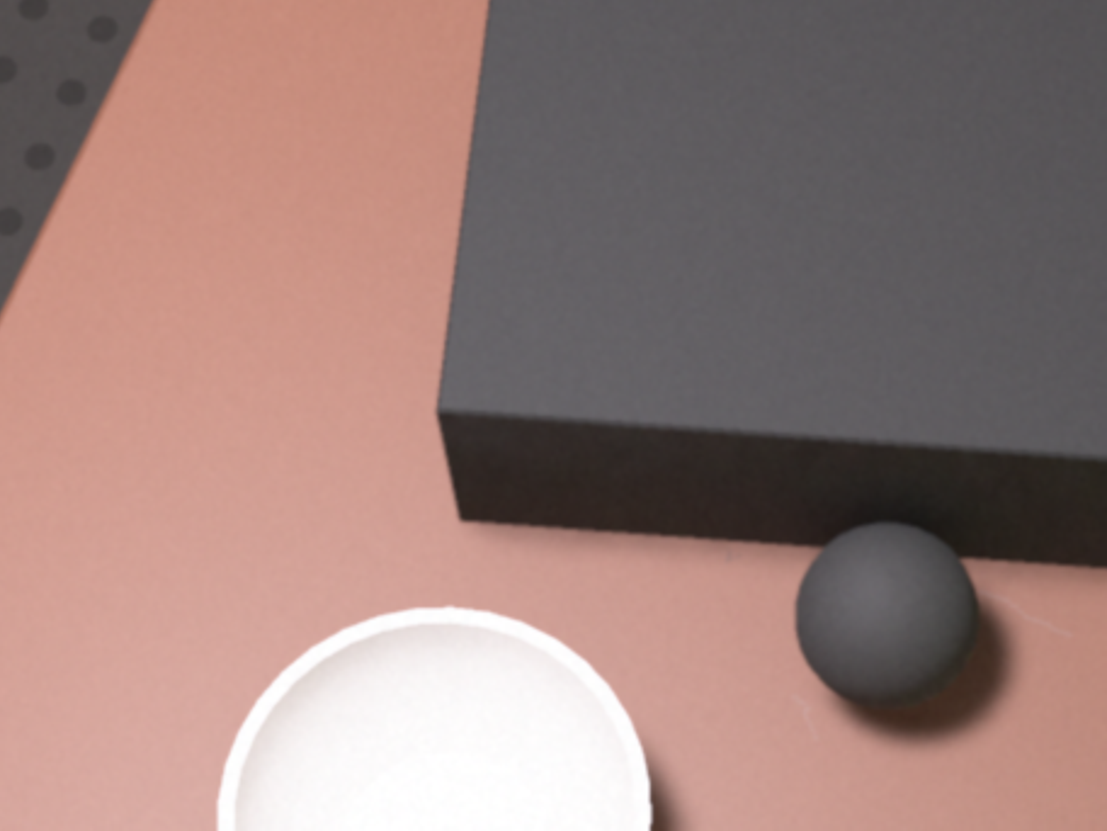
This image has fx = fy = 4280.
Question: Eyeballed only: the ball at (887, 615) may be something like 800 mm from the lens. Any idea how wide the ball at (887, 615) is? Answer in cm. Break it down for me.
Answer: Distance from the camera ≈ 97.8 cm
Endpoints: (795, 617), (977, 617)
Apparent size = 977 - 795 = 182 px
Real size = distance from the camera × apparent size / focal length = 97.8 × 182 / 4280 = 4.2 cm
